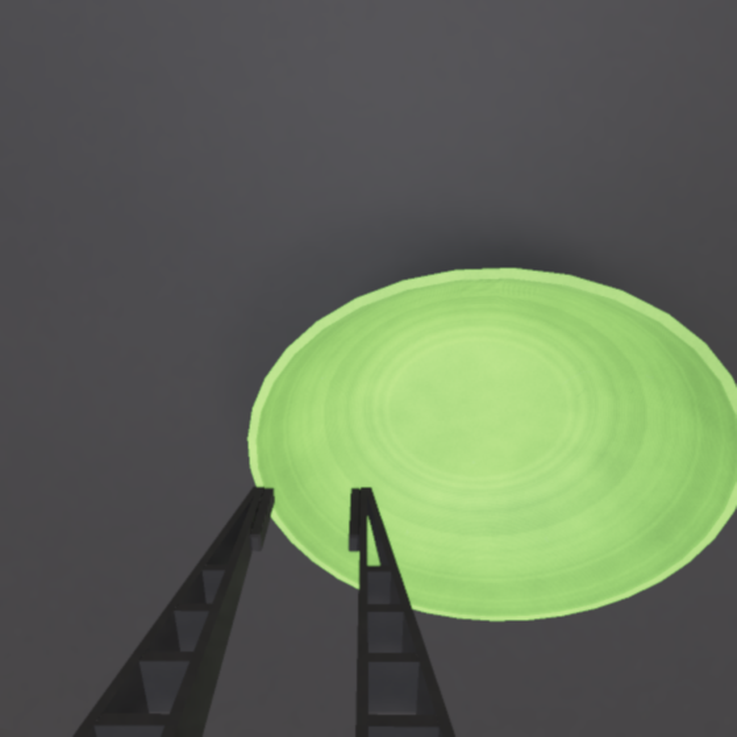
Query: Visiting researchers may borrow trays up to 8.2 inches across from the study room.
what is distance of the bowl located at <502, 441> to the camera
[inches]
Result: The depth is 9.4 inches.
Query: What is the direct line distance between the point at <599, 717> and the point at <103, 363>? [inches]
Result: Roughly 16 inches.
